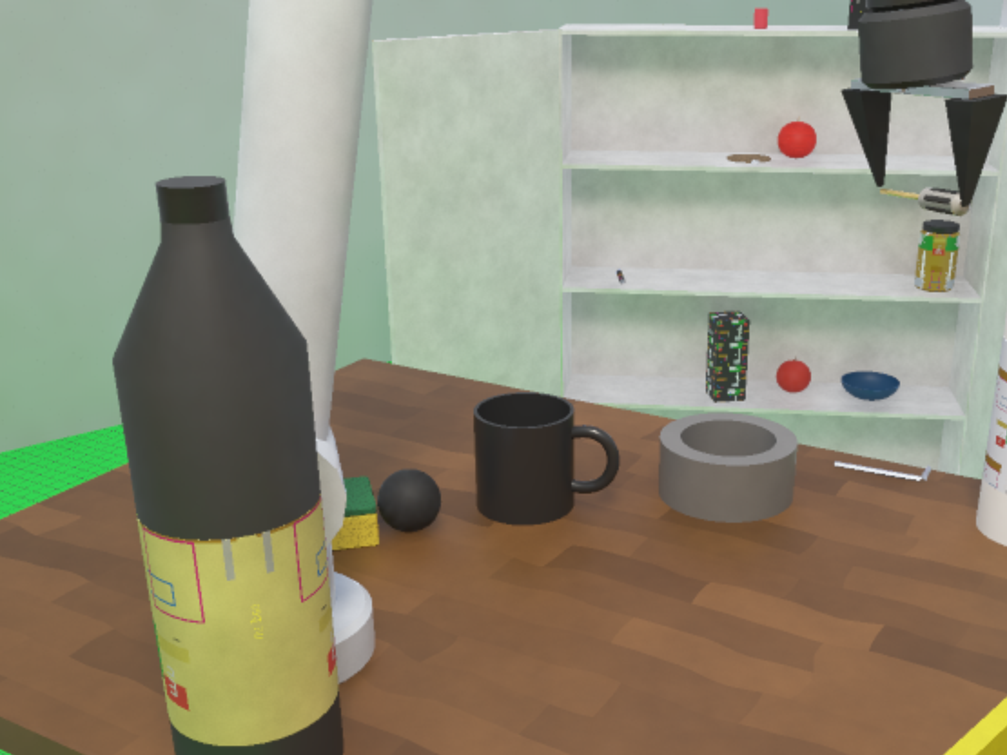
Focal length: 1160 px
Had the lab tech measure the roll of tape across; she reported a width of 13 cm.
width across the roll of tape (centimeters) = 13
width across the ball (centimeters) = 5.6
